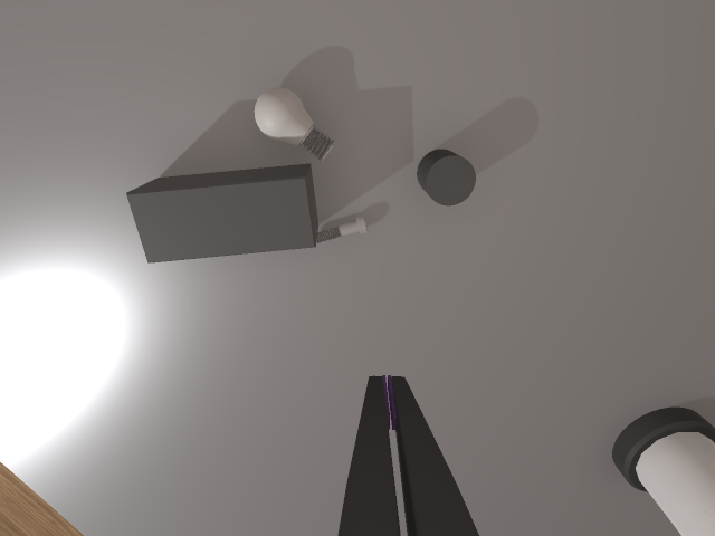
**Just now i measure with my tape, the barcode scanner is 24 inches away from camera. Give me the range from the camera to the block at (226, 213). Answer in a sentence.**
The camera sees the block at (226, 213) at a depth of 9.3 inches.

